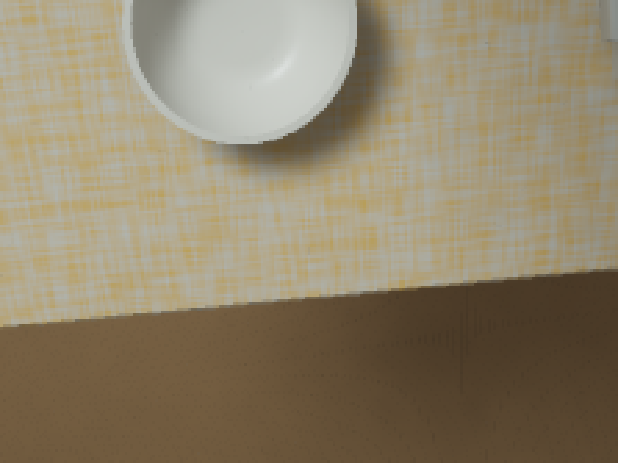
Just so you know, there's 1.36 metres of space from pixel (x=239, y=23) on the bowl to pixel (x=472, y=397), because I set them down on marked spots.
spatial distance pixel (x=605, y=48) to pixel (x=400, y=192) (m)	0.107
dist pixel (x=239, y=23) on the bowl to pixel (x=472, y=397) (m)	1.36
